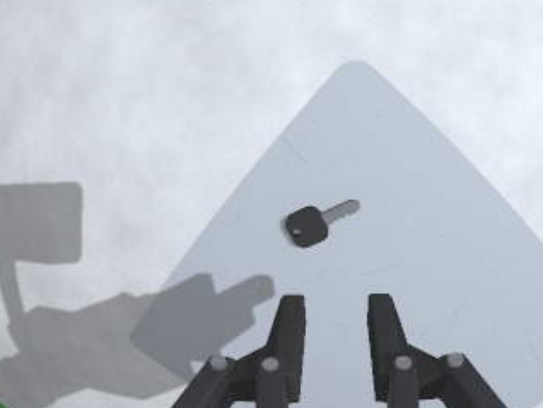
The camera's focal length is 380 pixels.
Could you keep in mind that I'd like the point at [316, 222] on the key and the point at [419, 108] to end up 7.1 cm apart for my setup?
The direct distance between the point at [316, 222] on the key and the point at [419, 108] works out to 7 cm.
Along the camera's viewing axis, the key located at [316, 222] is 17.4 cm out.
